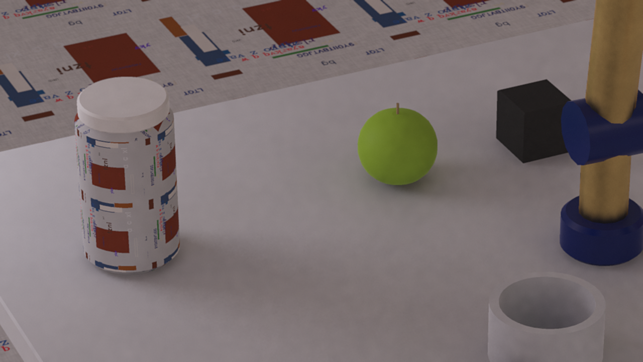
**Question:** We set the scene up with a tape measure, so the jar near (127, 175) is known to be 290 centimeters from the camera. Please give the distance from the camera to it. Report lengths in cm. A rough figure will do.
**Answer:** 290 centimeters

